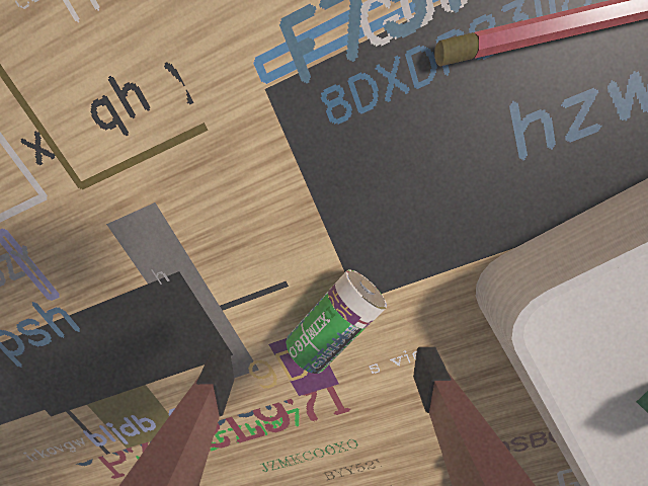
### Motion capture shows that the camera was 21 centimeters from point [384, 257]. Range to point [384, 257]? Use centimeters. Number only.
21

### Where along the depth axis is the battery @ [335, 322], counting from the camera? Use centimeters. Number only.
19

